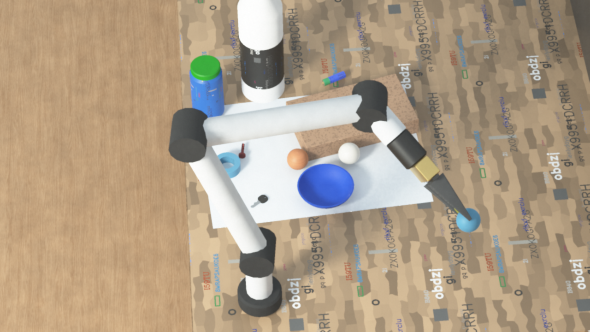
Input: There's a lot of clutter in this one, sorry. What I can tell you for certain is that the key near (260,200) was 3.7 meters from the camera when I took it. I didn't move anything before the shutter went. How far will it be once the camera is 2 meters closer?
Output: Going by the figure you gave, it's 1.7 meters.
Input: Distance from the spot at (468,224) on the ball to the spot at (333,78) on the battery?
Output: 0.69 meters
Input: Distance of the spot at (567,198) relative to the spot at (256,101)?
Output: 0.67 meters
